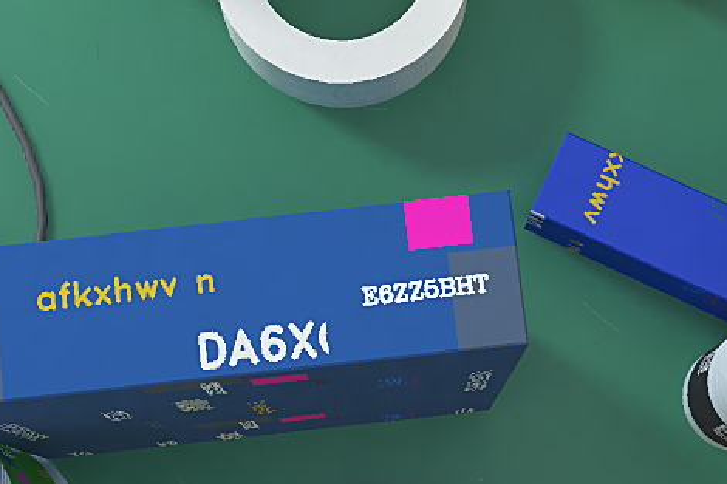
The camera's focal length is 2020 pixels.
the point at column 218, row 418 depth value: 78 cm
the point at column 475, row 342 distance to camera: 63 cm
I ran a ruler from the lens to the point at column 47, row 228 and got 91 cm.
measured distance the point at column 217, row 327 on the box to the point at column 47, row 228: 29 cm
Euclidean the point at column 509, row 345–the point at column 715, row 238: 25 cm
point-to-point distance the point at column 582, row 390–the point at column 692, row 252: 8 cm
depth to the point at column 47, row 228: 91 cm
